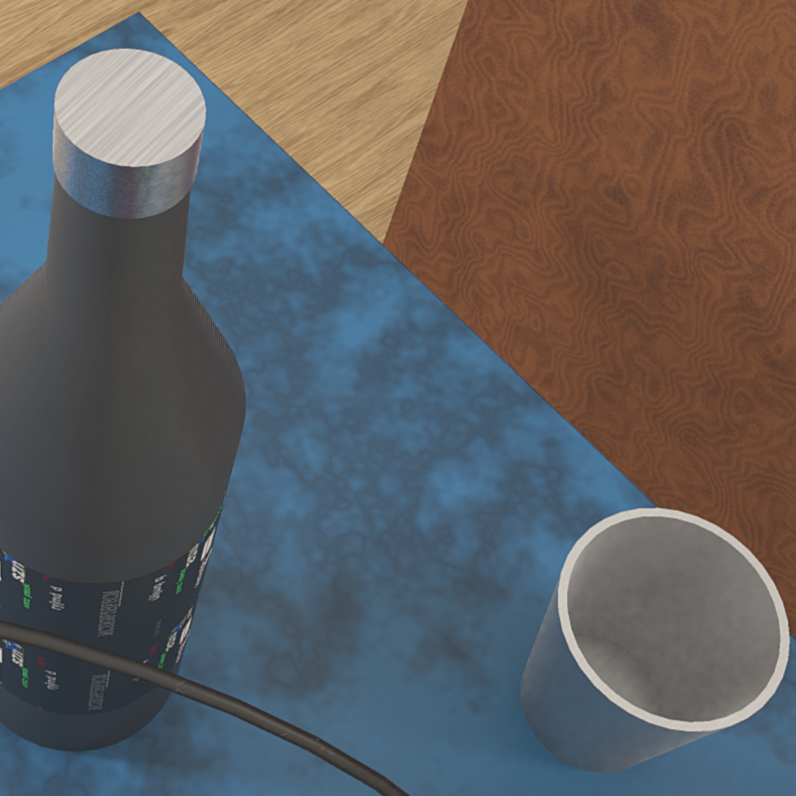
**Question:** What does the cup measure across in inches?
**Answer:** About 3.8 inches.

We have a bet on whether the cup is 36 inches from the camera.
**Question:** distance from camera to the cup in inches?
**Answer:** About 22.9 inches.

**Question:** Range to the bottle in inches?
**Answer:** About 14.6 inches.

